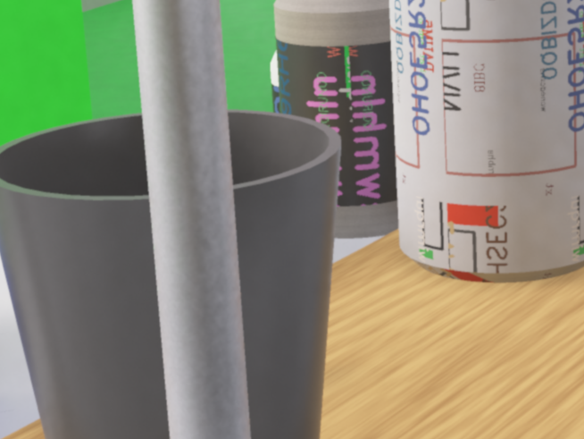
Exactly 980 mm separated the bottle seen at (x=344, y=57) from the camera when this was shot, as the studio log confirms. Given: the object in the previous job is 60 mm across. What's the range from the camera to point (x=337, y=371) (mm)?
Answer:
775
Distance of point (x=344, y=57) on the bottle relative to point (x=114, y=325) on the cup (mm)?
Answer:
474
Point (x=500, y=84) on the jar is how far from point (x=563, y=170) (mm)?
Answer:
58
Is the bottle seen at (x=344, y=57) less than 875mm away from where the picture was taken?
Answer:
no
